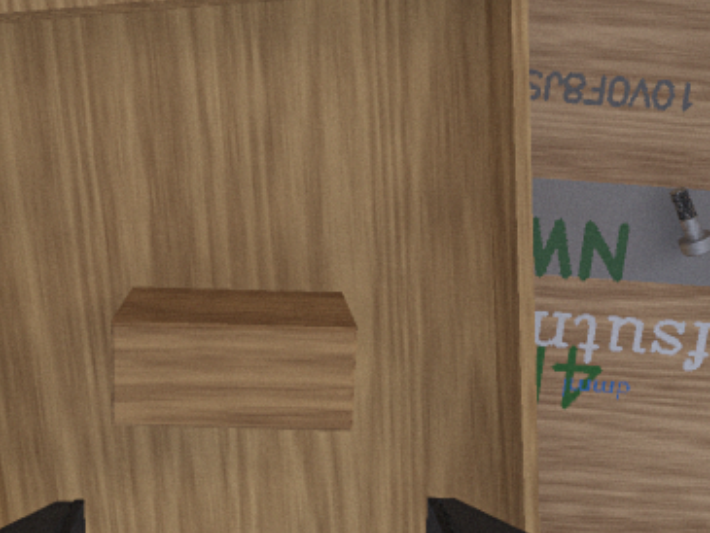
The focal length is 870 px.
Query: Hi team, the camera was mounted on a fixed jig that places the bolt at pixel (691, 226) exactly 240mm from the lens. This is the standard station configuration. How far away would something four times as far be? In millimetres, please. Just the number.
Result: 960
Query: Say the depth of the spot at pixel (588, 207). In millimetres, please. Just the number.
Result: 243
